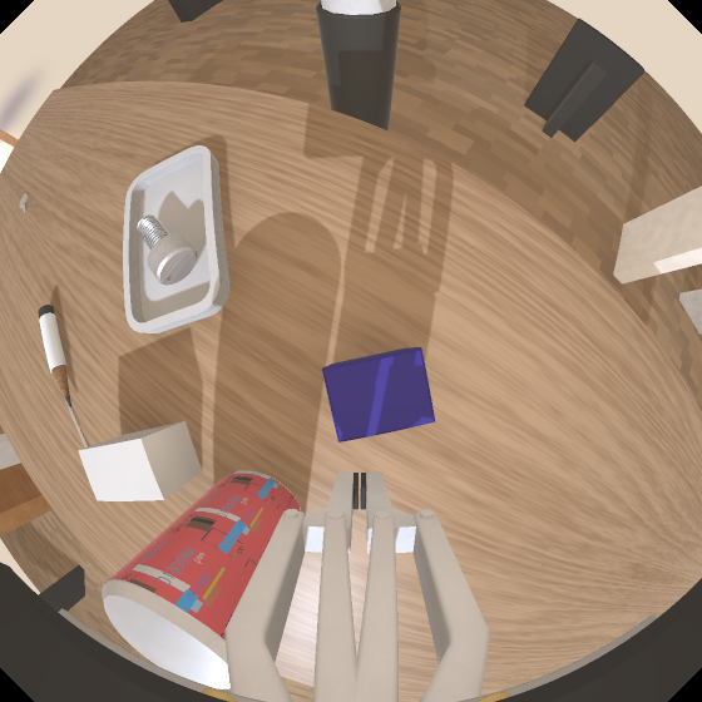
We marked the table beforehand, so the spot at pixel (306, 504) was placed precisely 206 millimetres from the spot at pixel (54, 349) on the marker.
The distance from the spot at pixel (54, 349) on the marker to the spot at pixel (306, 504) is 206 millimetres.
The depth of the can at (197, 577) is 58 millimetres.
